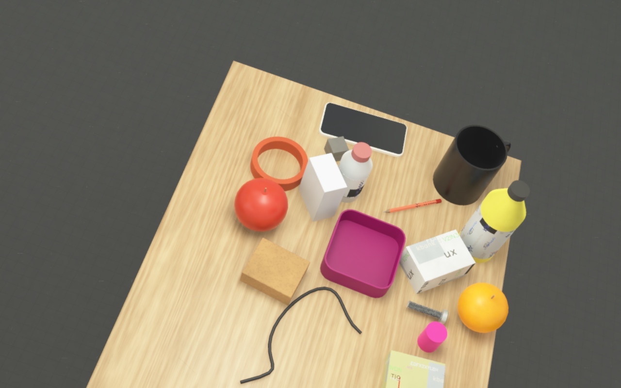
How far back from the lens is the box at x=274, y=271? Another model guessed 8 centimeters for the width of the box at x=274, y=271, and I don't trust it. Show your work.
Real span ~ 8.3 cm
Edge pixels: (250, 258), (299, 283)
Span in the image = sqrt((299 - 250)**2 + (283 - 258)**2) = 55 px
Focal length ~ 800 px
Depth = focal length * real span / span in the image = 800 * 8.3 / 55 = 120.7 cm
